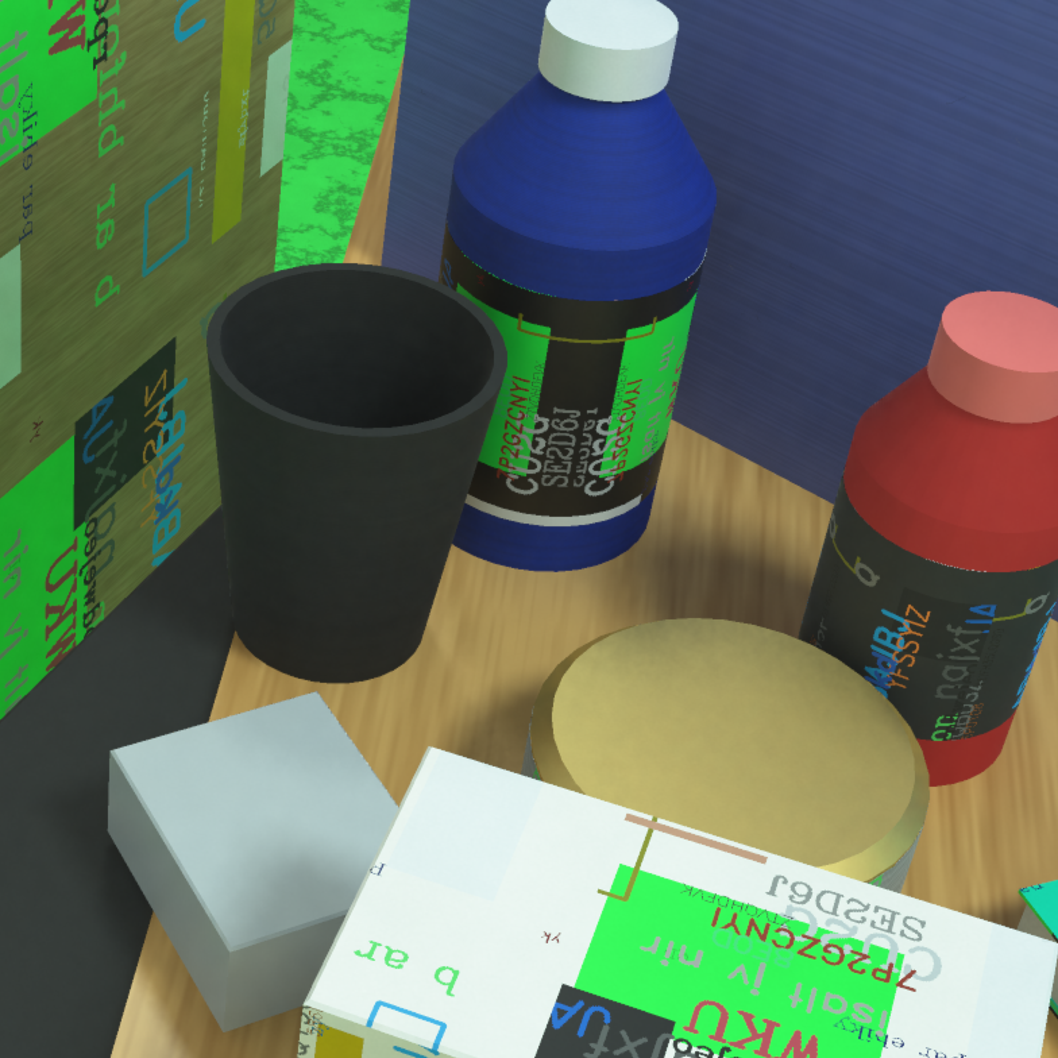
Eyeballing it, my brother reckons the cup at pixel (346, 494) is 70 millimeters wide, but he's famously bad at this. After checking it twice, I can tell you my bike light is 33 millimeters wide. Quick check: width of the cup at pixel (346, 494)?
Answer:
59 millimeters
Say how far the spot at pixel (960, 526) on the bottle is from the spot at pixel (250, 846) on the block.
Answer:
164 millimeters
